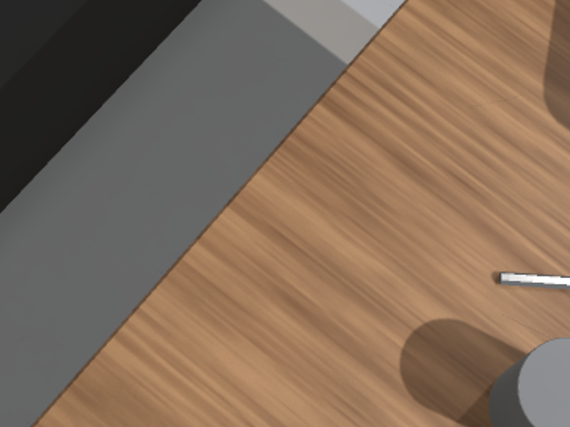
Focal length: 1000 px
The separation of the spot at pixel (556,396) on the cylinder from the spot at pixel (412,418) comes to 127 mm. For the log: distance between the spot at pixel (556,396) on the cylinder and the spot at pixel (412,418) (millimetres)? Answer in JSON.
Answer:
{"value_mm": 127}
